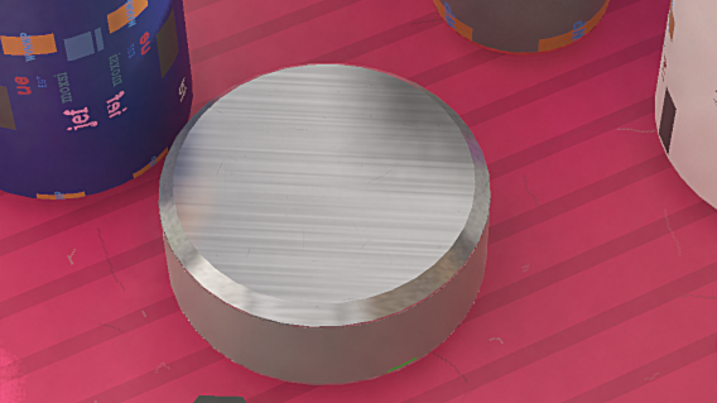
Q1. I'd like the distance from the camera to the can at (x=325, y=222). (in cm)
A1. 51.2

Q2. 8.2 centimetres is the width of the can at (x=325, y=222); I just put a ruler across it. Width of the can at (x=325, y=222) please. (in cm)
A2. 8.2

